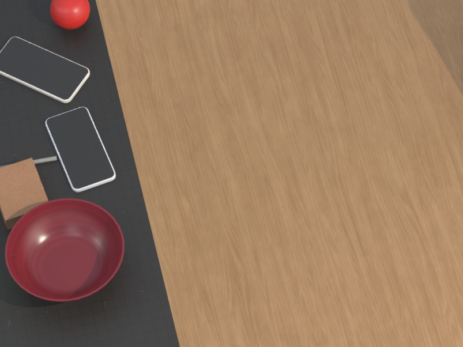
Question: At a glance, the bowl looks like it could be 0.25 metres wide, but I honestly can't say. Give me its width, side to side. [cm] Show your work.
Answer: Distance from the camera: about 320.8 cm
Opposite edges: (5, 250), (124, 250)
Apparent size = 124 - 5 = 119 px
Focal length: about 2070 px
Physical size = distance from the camera * apparent size / focal length = 320.8 * 119 / 2070 = 18.4 cm
